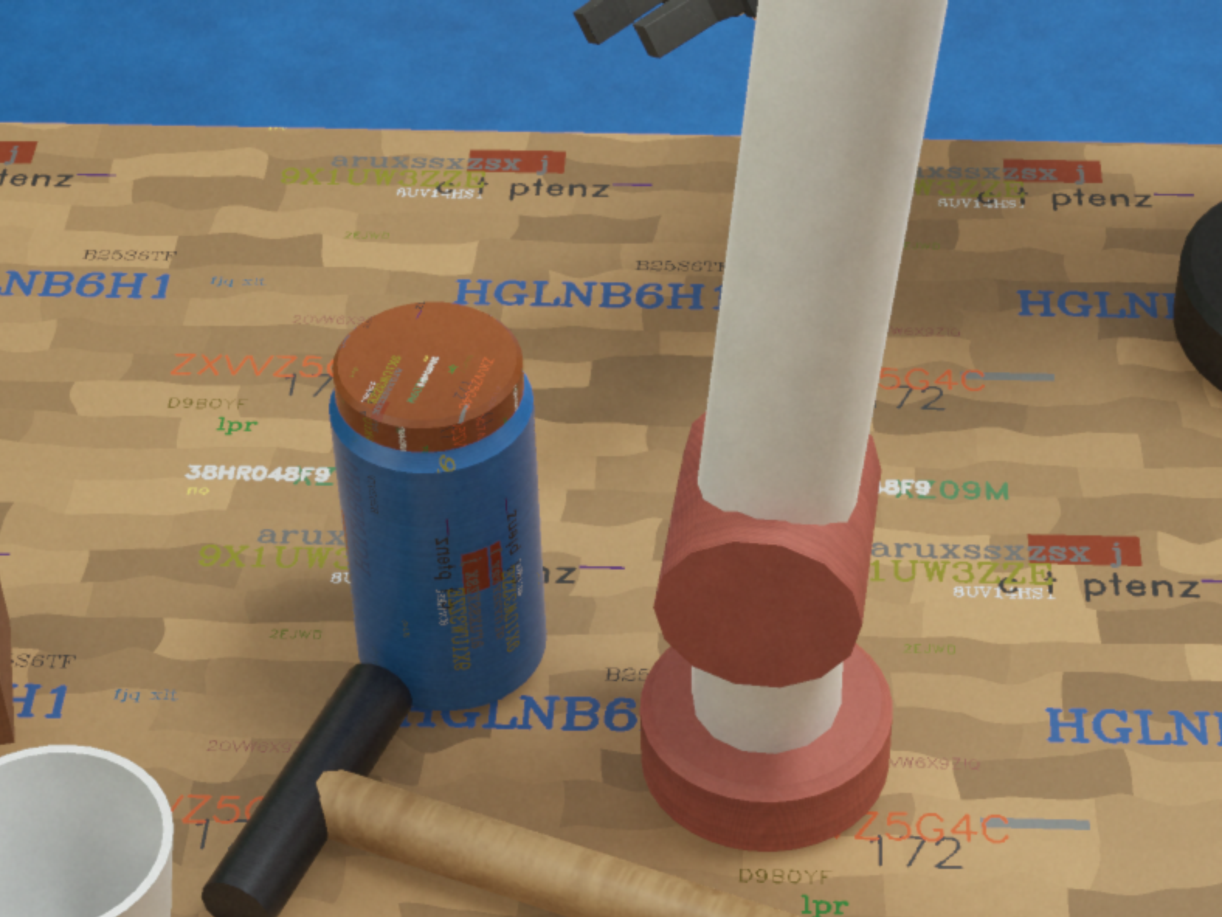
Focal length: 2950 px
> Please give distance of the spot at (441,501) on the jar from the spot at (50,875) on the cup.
18 cm
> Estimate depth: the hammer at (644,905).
100 cm
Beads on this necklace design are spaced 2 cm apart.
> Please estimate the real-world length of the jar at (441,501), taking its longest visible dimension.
15 cm
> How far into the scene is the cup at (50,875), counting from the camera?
100 cm
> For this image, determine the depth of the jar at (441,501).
101 cm
